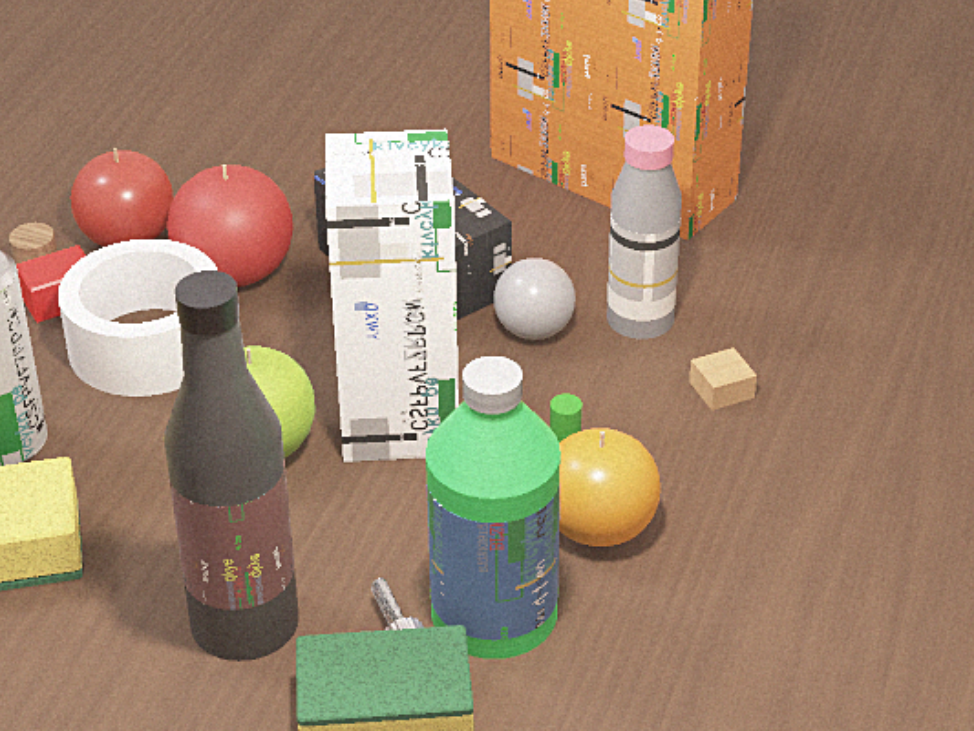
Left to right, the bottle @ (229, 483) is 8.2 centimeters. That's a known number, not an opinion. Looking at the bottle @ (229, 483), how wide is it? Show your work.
True span = 8.2 cm (as stated)
There's nothing to calculate: the width is 8.2 cm.
